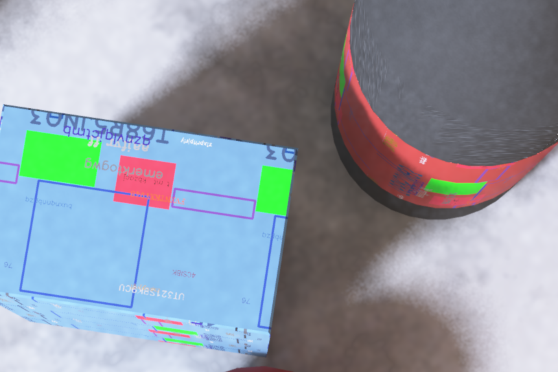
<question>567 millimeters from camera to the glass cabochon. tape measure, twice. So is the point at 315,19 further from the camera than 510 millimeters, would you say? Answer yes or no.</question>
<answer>Yes</answer>
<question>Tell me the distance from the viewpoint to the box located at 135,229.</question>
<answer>The box located at 135,229 sits about 619 millimeters away.</answer>
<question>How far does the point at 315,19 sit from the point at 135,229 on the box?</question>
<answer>About 210 millimeters.</answer>
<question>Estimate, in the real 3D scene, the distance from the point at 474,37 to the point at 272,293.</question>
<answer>Straight line: 128 millimeters.</answer>
